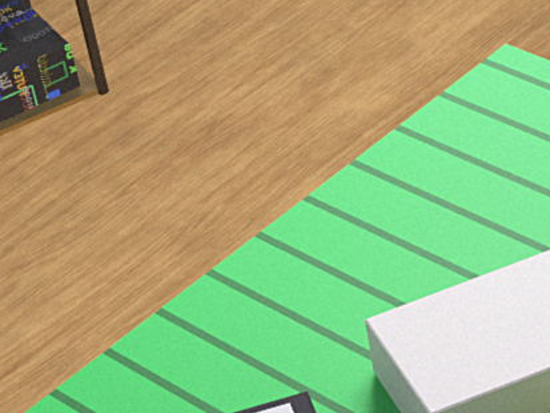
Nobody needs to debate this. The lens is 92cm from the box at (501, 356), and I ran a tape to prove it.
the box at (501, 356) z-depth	92cm
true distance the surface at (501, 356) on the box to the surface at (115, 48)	182cm
